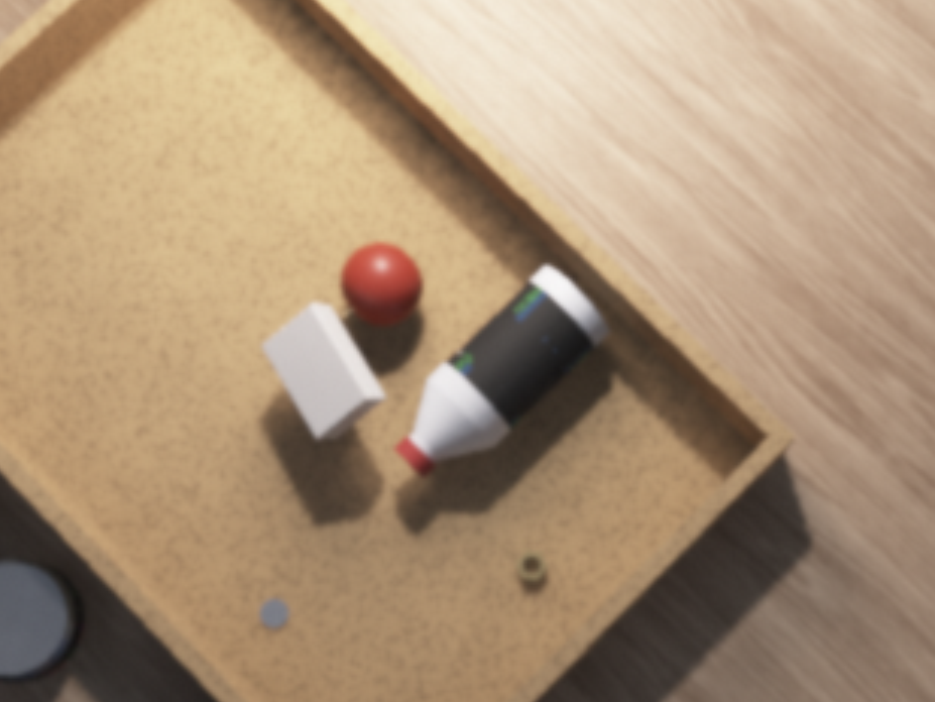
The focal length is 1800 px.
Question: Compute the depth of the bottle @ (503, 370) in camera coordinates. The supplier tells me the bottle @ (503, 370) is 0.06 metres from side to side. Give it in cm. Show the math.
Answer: True size = 6.0 cm, as given
Edges: (464, 348), (525, 411)
Apparent size = √((525 - 464)² + (411 - 348)²) = 88 px
Distance from the camera = focal length · true size / apparent size = 1800 · 6.0 / 88 = 122.7 cm
